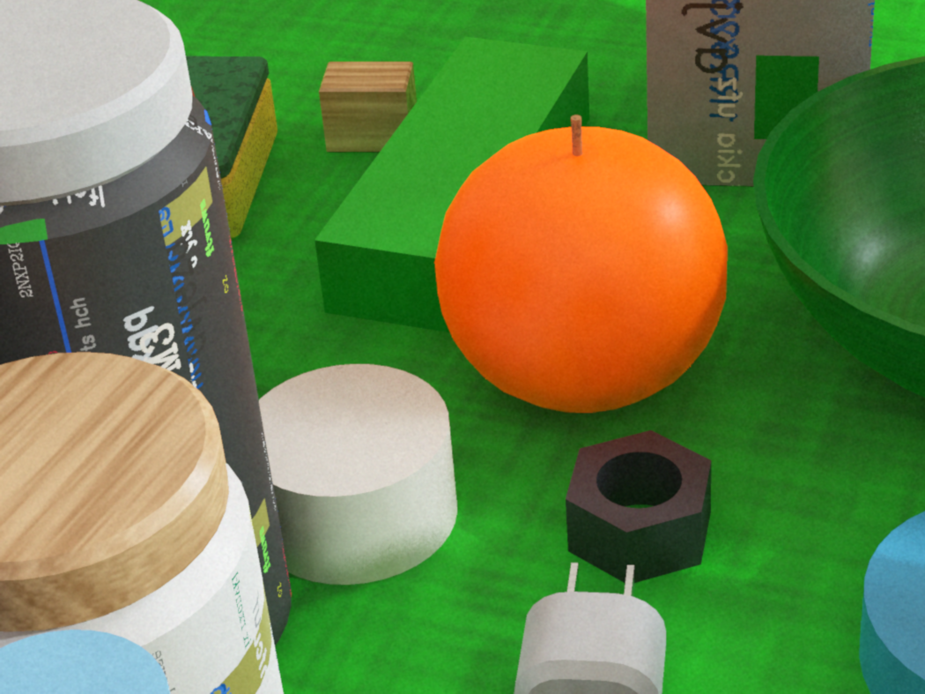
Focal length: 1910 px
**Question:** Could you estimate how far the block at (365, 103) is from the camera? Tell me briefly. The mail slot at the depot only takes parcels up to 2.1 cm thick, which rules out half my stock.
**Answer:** Close to 59.5 cm.

